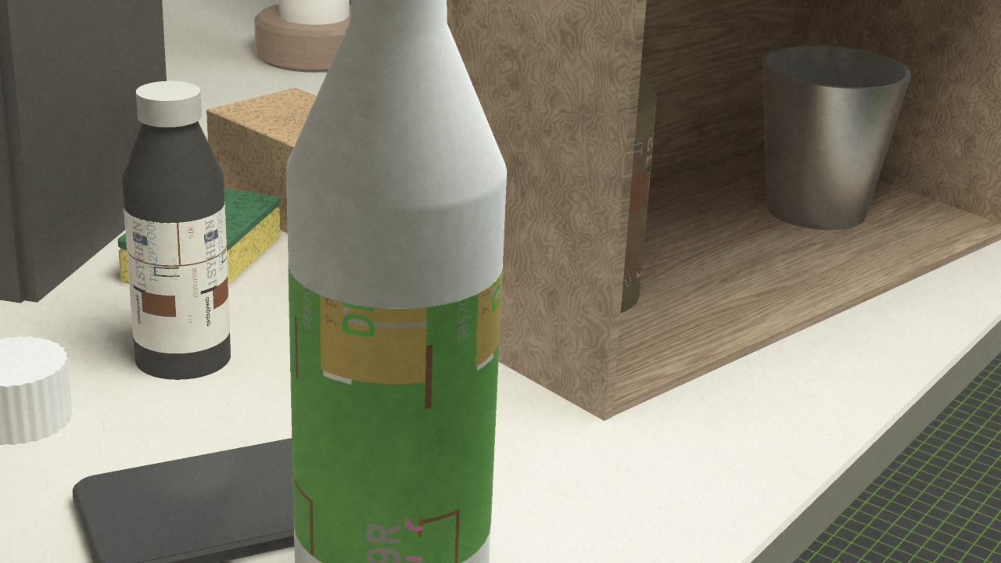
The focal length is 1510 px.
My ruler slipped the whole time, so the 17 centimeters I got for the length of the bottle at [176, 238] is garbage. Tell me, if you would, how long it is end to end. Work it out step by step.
Depth ≈ 73.9 cm
Endpoints: (166, 82), (185, 379)
Apparent span = sqrt((185 - 166)^2 + (379 - 82)^2) = 298 px
Actual span = depth * apparent span / focal length = 73.9 * 298 / 1510 = 14.6 cm
